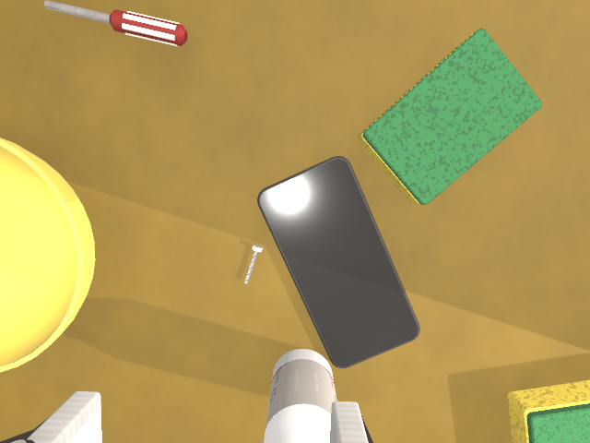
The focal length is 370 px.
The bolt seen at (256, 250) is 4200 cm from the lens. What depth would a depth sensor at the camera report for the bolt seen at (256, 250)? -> It looks closer to 25.4 cm, so I'd double-check that 4200 cm.
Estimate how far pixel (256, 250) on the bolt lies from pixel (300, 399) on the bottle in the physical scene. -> The distance is about 9.7 cm.
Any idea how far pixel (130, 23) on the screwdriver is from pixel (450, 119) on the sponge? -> Close to 20.6 cm.
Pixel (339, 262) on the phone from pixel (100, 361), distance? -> The distance is about 19.3 cm.
